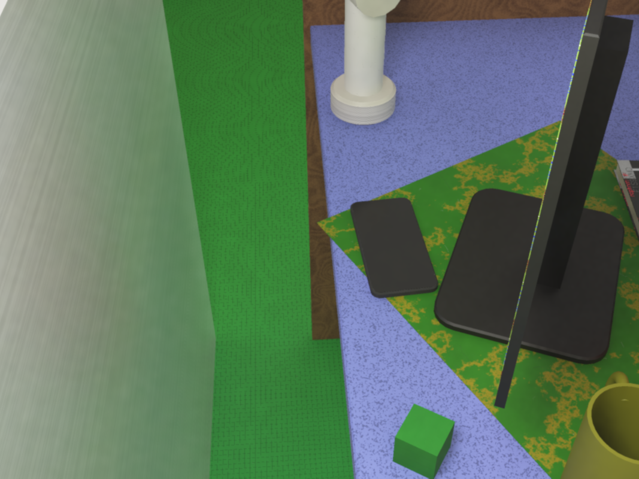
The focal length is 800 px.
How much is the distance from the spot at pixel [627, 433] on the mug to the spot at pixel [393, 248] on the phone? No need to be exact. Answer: 31 cm.
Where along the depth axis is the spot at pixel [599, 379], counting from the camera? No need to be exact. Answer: 73 cm.
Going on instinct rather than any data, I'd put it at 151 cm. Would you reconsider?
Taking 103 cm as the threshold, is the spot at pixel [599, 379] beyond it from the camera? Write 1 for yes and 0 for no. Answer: 0
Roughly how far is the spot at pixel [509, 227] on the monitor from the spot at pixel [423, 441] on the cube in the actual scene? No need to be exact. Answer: 31 cm.
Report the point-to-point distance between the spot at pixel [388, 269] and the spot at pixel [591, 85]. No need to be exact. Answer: 28 cm.
